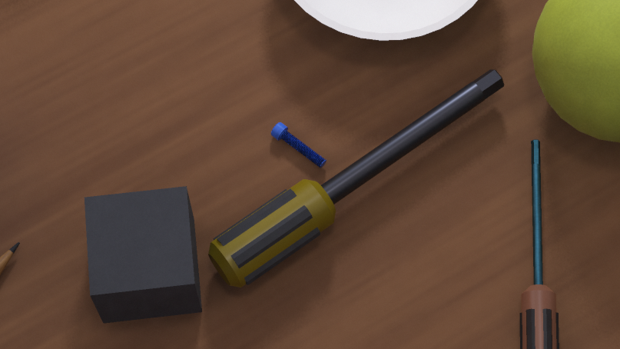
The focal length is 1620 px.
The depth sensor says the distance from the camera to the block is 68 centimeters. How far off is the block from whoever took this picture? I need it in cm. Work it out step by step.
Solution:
Depth = 68.0 cm (your figure)
Answer: 68.0 cm
